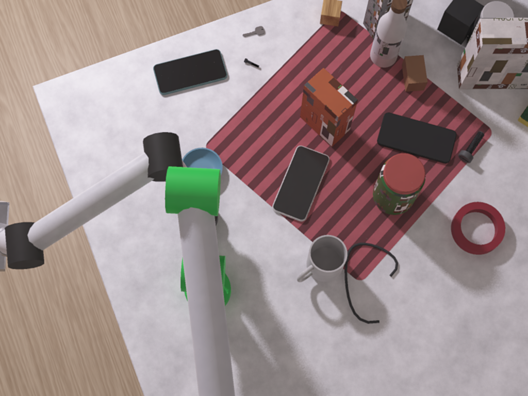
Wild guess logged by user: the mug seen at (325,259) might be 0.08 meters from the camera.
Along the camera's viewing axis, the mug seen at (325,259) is 1.83 meters out.
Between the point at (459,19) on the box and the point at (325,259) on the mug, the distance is 0.59 meters.
